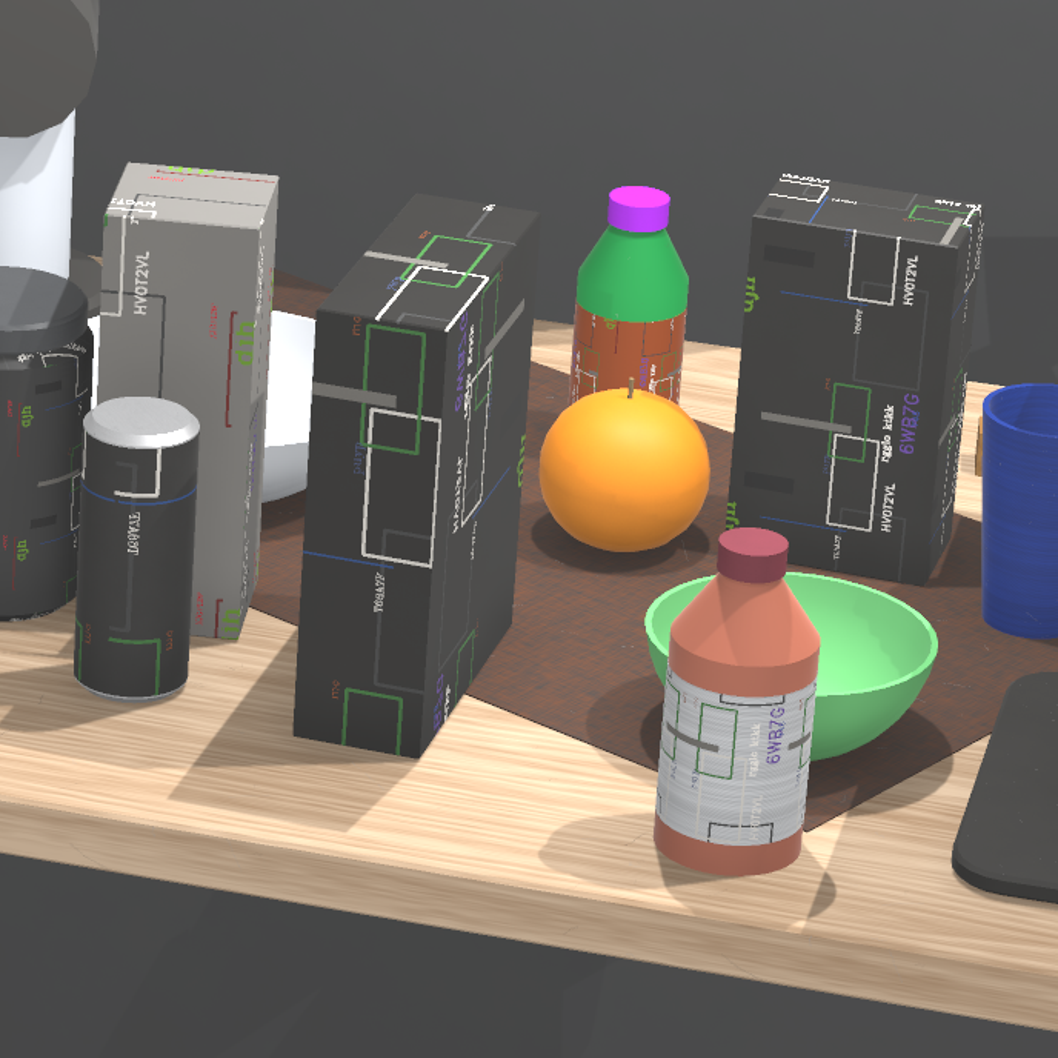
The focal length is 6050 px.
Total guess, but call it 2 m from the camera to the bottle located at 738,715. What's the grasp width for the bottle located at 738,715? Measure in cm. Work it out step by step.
Depth ≈ 262.6 cm
Edges: (664, 694), (814, 708)
Apparent span = √((814 − 664)² + (708 − 694)²) = 151 px
Actual span = depth × apparent span / focal length = 262.6 × 151 / 6050 = 6.6 cm
